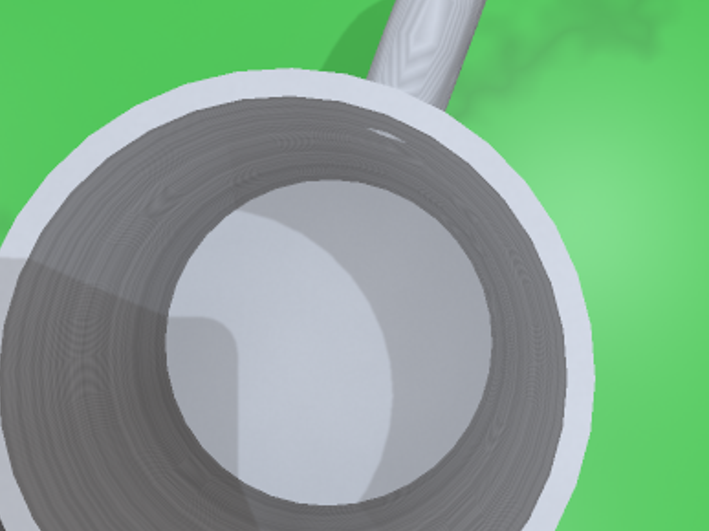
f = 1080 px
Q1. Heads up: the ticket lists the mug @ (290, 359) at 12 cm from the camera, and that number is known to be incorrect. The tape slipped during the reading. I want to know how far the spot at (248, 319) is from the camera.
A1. around 19.9 cm

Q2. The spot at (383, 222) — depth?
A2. around 19.9 cm

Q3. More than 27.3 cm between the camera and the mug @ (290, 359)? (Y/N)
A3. N

